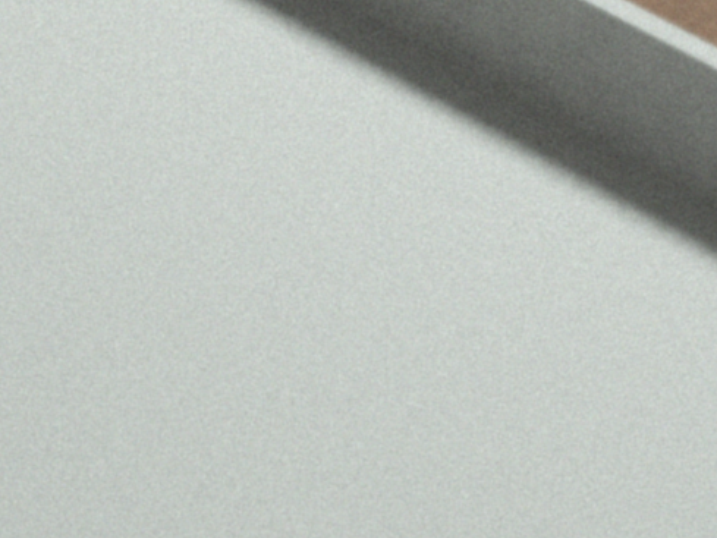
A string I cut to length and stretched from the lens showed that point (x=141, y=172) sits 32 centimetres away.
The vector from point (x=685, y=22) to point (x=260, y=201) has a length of 11 centimetres.
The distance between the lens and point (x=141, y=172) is 32 centimetres.
